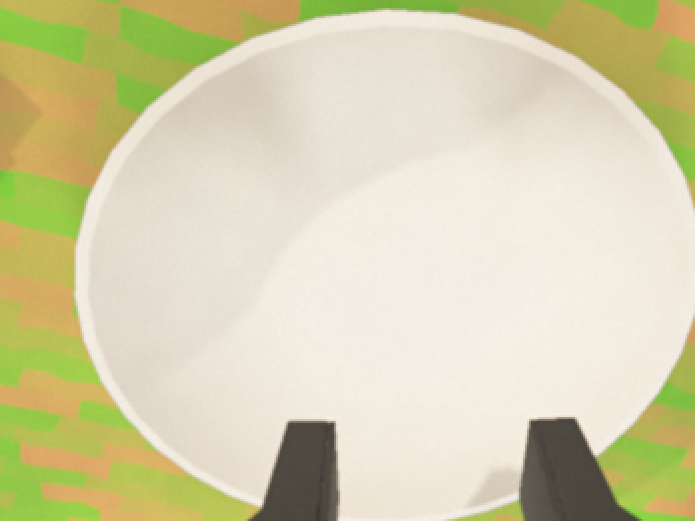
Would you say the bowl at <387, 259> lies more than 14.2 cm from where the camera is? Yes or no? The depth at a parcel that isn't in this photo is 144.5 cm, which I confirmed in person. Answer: Yes
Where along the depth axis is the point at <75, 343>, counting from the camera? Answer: 21.3 cm
